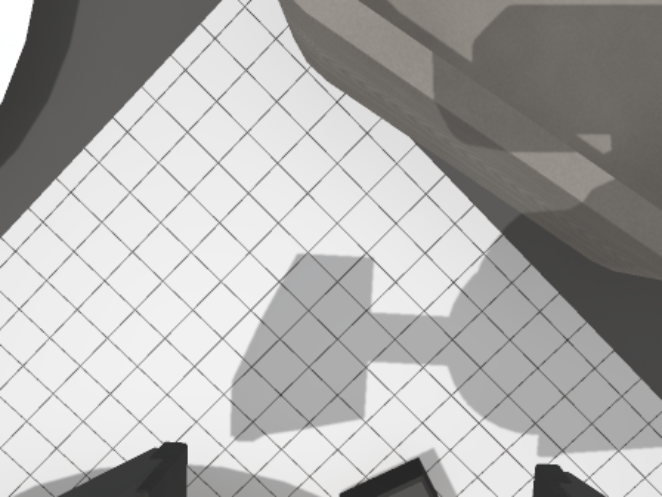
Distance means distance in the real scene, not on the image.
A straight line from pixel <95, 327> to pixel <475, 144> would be 5.1 in long.
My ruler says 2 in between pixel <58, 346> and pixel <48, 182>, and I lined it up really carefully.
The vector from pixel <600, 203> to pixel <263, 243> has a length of 3.8 in.
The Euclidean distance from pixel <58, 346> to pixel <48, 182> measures 2 in.
